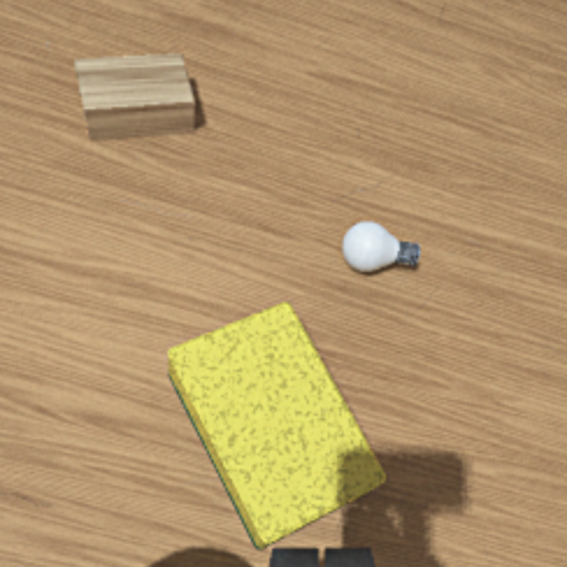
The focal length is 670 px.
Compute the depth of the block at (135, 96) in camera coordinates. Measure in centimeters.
The depth is 35.3 centimeters.
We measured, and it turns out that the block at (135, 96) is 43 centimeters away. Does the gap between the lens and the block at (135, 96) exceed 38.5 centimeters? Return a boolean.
true
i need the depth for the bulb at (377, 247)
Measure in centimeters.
It's 40.9 centimeters away.
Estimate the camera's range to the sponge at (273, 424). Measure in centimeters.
Depth: 33.8 centimeters.
